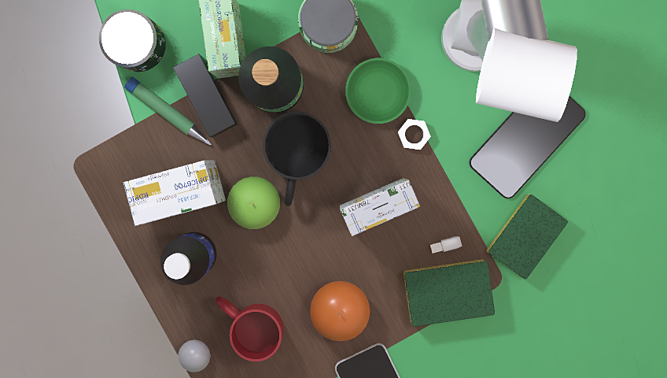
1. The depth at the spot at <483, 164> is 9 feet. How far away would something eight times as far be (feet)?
72 feet
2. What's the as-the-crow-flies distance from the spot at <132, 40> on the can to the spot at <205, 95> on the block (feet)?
About 0.6 feet
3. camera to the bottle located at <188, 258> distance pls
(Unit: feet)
About 8.1 feet
